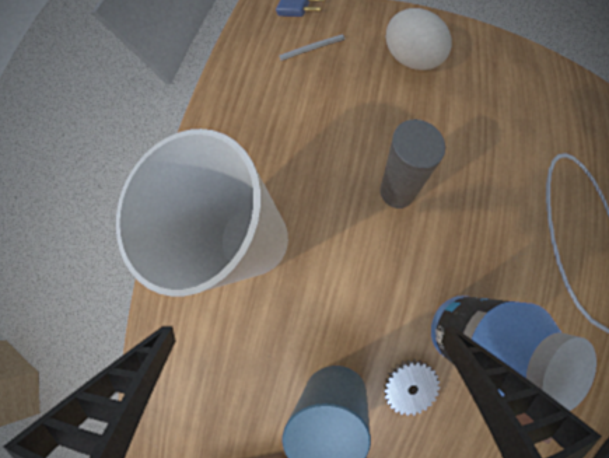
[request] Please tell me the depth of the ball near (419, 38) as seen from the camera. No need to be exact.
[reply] 0.2 metres
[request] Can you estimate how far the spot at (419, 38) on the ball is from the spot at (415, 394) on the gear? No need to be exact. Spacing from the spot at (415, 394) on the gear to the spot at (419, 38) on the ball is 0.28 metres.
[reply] 0.28 metres
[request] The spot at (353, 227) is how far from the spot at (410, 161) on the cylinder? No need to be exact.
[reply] 0.1 metres
